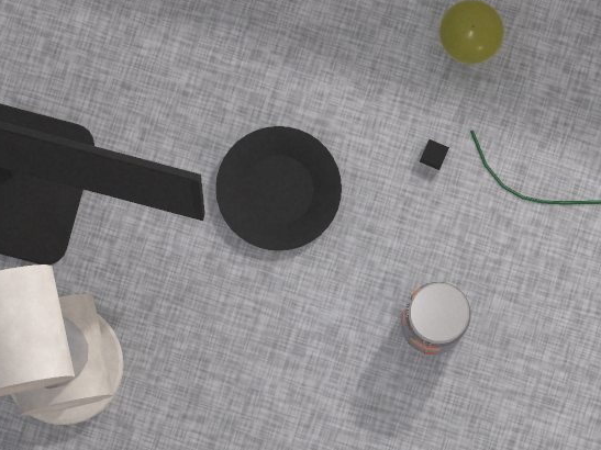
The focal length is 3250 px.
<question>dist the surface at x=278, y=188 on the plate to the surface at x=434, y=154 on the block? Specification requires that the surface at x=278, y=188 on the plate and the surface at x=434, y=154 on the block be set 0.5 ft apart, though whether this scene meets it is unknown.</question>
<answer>Approximately 0.6 ft</answer>
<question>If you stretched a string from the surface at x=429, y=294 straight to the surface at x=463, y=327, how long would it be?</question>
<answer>Approximately 0.2 ft</answer>
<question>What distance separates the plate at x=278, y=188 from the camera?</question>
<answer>Approximately 12.4 ft</answer>
